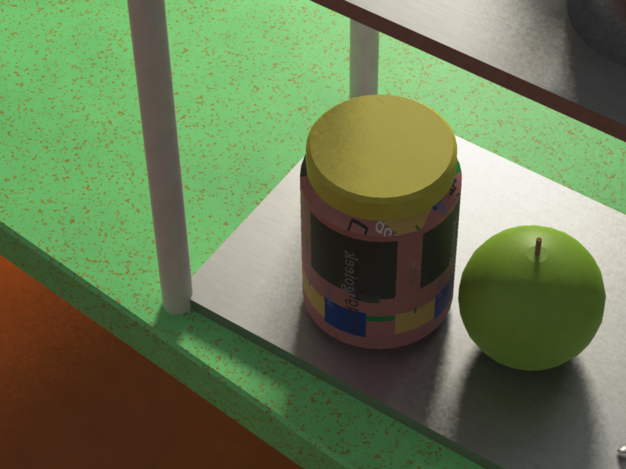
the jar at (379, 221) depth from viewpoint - 80 cm.
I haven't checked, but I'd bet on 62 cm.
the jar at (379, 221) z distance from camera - 80 cm.
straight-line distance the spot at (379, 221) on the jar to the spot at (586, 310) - 11 cm.
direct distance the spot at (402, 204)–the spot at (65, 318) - 92 cm.
